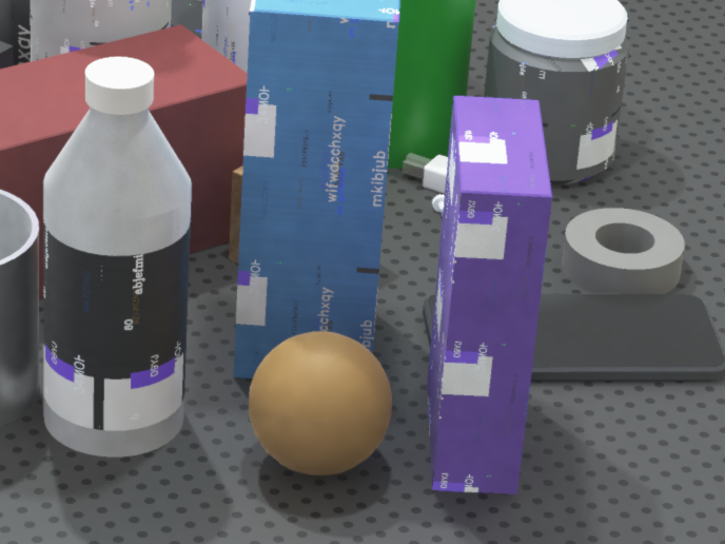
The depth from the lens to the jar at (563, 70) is 1.416 m.
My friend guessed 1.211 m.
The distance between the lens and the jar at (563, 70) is 1.416 m.
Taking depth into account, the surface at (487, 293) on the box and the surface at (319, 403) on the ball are 0.092 m apart.
